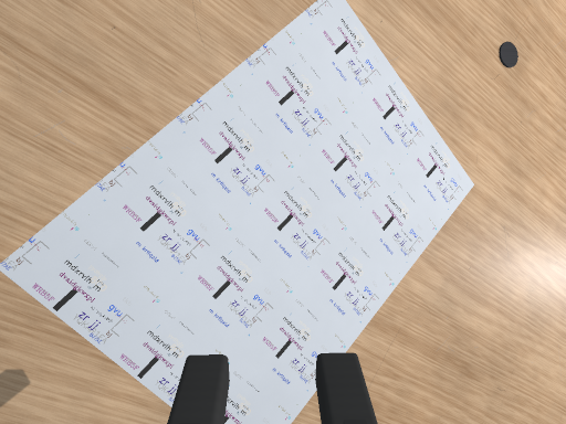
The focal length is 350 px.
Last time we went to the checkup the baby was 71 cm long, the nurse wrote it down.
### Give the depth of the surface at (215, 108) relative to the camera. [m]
0.238

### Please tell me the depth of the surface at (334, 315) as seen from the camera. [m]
0.27

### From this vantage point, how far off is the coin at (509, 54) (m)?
0.343

